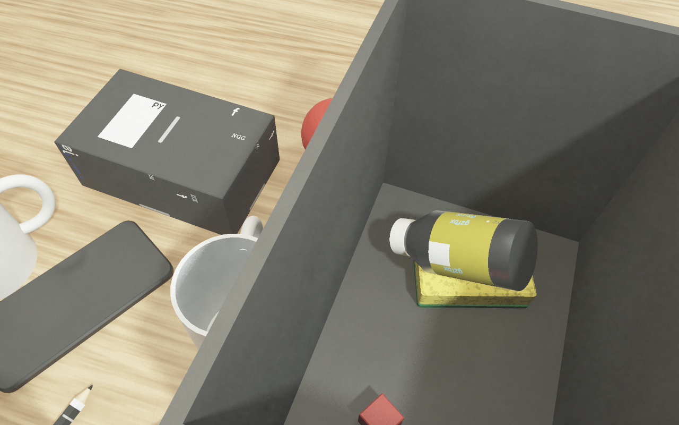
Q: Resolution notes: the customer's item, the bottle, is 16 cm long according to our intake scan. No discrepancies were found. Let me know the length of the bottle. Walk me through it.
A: True size ≈ 16.0 cm, as given
There's nothing to calculate: the length is 16.0 cm.
